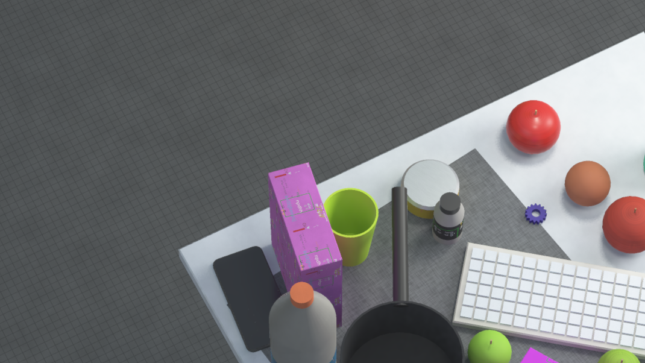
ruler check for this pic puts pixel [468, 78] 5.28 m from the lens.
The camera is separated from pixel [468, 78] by 5.28 m.
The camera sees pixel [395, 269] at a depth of 3.7 m.
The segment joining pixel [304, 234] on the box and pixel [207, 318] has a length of 1.42 m.
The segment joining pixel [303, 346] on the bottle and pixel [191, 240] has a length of 1.65 m.
